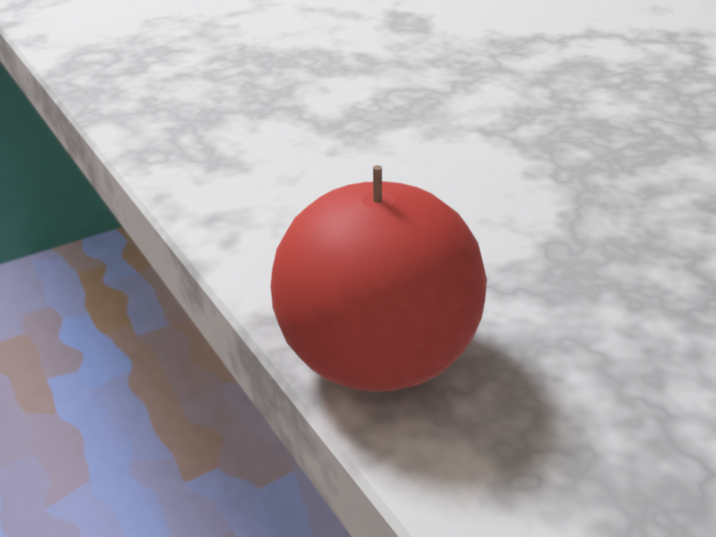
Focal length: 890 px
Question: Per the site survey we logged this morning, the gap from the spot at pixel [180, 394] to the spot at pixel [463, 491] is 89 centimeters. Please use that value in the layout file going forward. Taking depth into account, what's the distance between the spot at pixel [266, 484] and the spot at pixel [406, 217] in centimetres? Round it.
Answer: 78

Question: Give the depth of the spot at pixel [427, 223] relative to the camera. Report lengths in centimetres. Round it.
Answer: 18

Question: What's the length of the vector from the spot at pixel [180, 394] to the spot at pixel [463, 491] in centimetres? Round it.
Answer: 89

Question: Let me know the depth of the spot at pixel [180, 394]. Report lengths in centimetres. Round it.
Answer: 103

